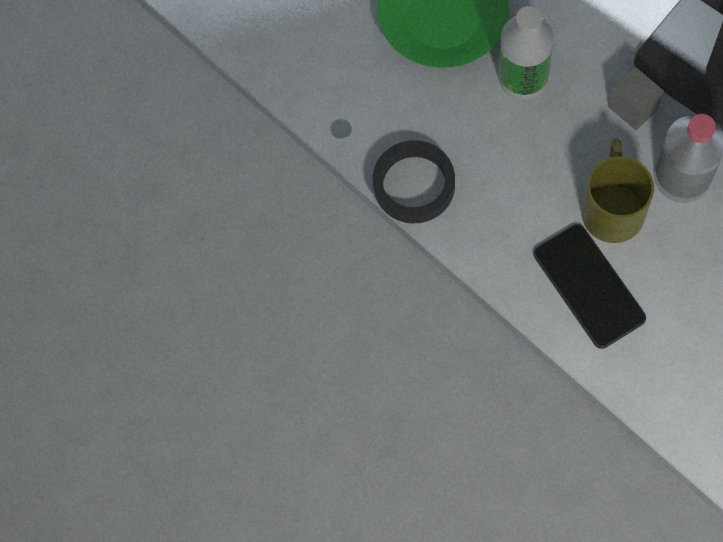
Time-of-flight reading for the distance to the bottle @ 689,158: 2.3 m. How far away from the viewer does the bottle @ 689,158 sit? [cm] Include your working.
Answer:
Distance from the camera = 230.0 cm (from the question)
There's nothing to calculate: the depth is 230.0 cm.
